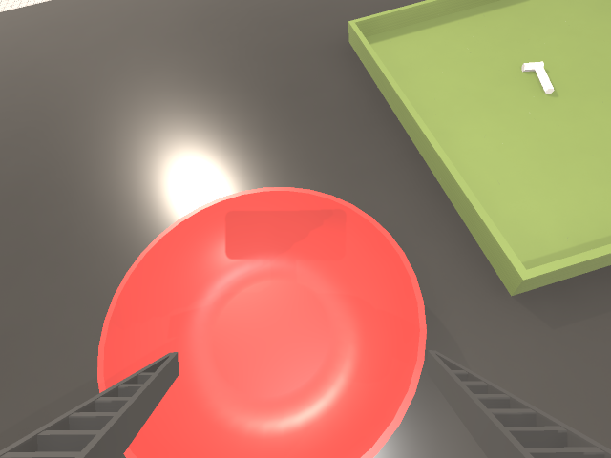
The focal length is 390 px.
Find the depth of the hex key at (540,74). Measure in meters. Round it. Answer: 0.31m
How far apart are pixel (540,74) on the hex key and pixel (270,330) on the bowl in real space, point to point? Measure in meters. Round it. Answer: 0.29m
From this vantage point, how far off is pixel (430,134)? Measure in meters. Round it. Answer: 0.27m
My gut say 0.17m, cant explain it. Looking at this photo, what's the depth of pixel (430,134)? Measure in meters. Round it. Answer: 0.27m
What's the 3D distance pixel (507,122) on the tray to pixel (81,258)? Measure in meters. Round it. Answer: 0.33m
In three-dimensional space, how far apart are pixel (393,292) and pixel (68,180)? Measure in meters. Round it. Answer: 0.28m
